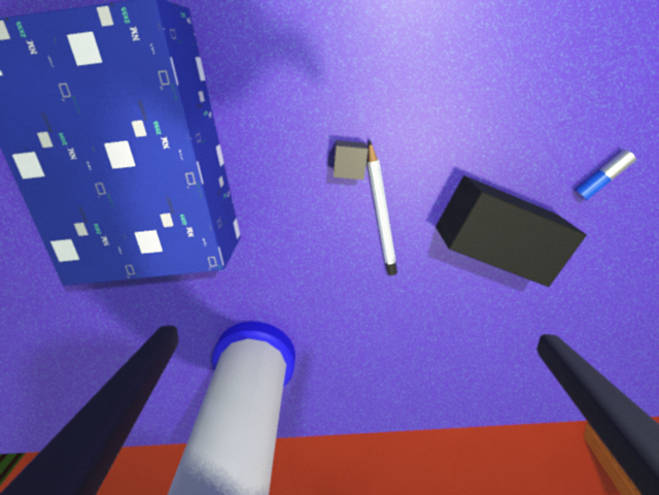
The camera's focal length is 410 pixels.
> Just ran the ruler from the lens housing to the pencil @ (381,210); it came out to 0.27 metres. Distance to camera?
0.27 metres
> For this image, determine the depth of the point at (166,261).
0.24 metres
